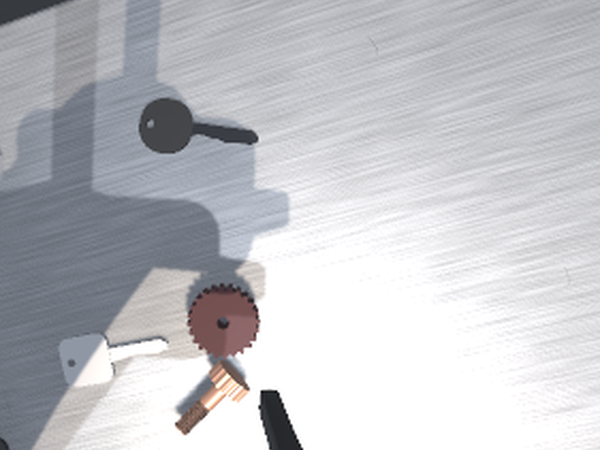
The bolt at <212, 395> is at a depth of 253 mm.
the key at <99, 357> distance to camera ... 256 mm.
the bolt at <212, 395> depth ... 253 mm.
